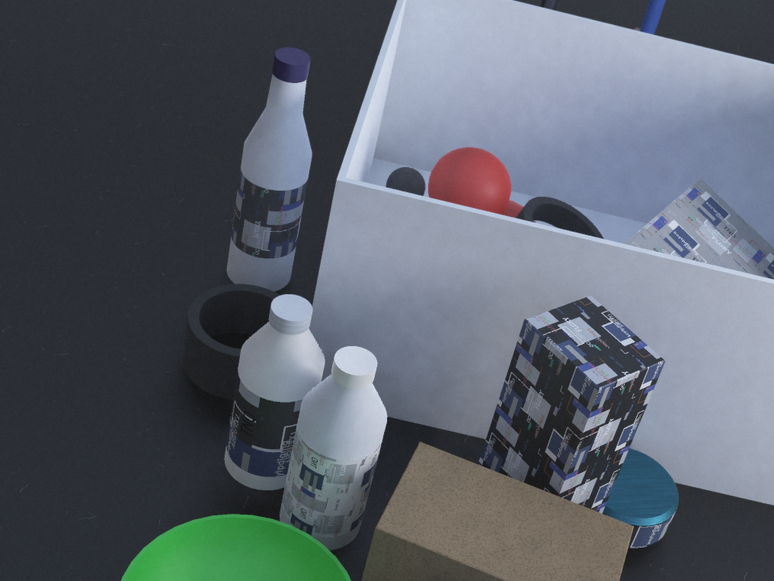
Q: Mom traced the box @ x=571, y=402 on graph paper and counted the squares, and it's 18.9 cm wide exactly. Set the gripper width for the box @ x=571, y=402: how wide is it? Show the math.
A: Physical size ≈ 18.9 cm (from the question)
Answer: 18.9 cm
